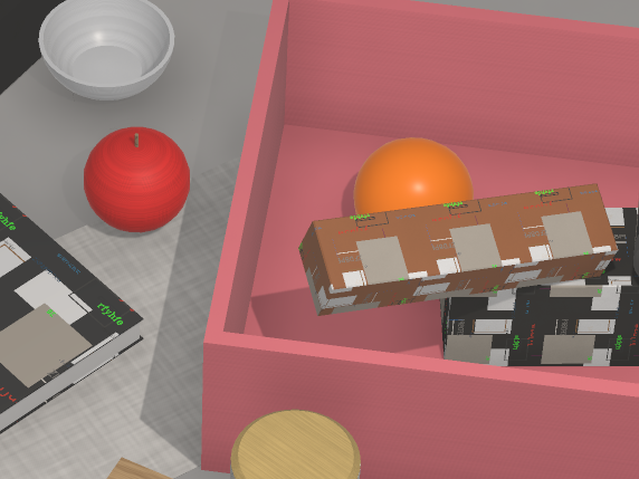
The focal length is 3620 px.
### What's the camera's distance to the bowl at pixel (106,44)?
about 2.4 m

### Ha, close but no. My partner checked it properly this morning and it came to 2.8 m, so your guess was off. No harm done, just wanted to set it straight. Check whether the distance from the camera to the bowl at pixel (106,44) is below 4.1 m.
yep

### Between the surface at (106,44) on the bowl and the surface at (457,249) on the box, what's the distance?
about 0.4 m

